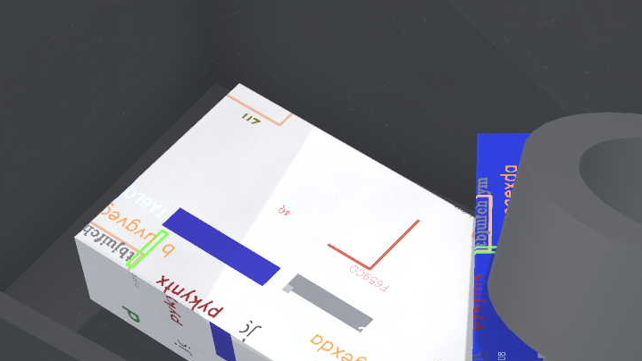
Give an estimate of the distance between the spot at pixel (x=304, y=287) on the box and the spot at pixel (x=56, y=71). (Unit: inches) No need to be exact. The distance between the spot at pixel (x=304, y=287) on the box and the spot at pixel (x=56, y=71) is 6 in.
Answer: 6
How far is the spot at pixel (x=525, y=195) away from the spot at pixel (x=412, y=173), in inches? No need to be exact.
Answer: 10
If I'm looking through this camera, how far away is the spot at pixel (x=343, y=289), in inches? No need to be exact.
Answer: 42
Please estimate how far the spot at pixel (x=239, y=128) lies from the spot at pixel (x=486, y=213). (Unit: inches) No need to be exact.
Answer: 4
